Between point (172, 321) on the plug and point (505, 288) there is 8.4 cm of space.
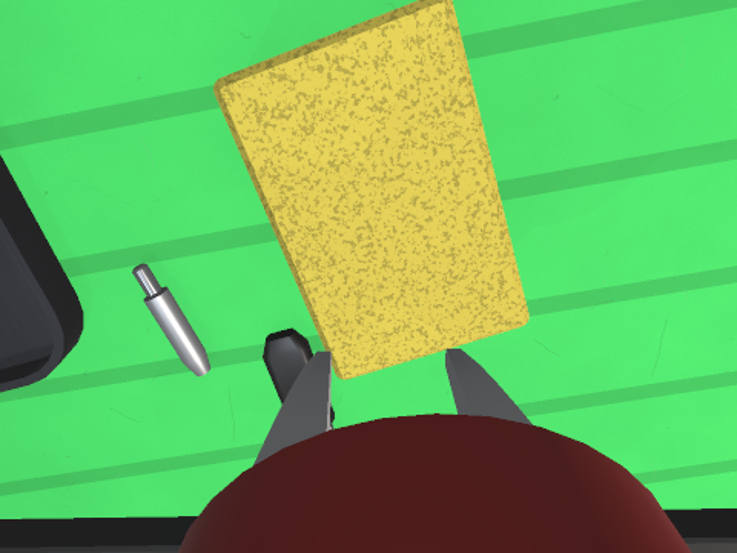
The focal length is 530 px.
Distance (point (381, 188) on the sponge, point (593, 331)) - 8.5 cm
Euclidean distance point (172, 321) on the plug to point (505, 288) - 8.4 cm
